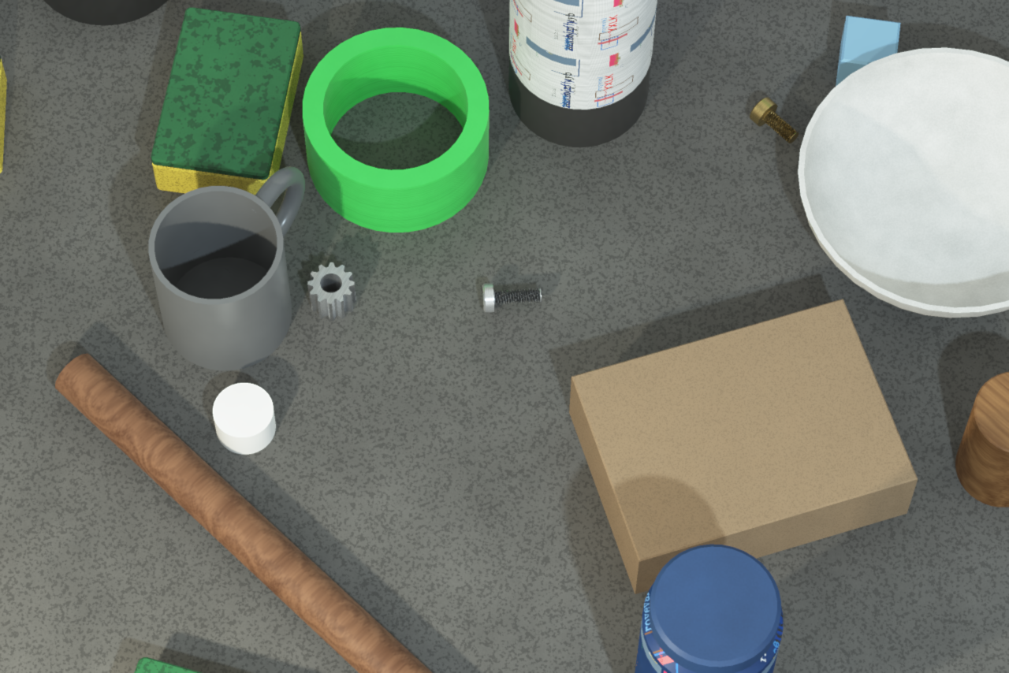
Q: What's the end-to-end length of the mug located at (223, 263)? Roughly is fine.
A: 0.1 metres
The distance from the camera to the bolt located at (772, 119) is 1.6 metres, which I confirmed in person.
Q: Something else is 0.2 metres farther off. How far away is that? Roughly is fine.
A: 1.8 metres
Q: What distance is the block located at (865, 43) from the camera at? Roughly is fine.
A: 1.6 metres
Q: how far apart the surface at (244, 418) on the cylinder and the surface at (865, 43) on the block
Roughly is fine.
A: 0.4 metres
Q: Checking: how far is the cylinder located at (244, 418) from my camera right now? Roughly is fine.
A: 1.5 metres
